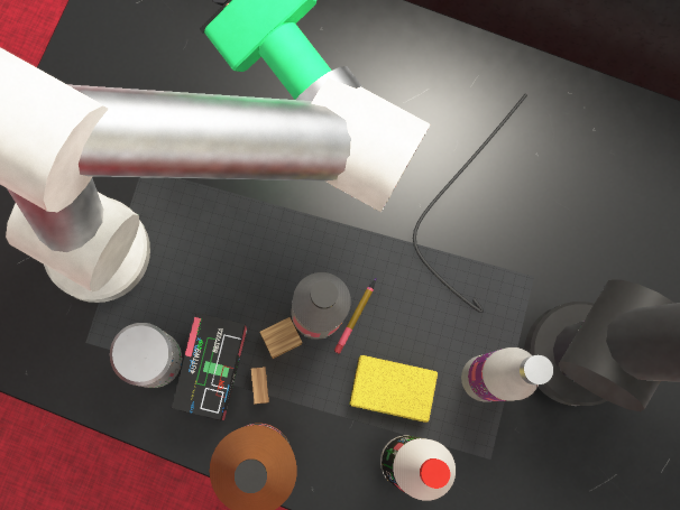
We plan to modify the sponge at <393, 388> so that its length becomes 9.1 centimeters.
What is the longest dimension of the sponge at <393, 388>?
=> 10.2 centimeters.
